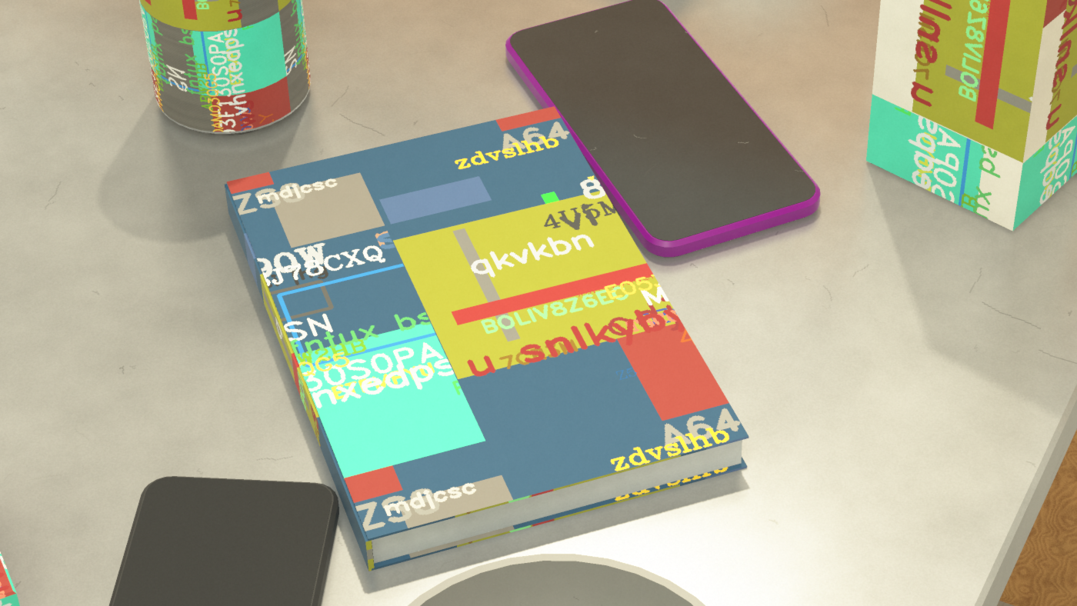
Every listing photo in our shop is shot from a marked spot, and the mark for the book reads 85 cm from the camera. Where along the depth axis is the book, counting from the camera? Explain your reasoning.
Depth ≈ 85.0 cm (as stated)
Answer: 85.0 cm
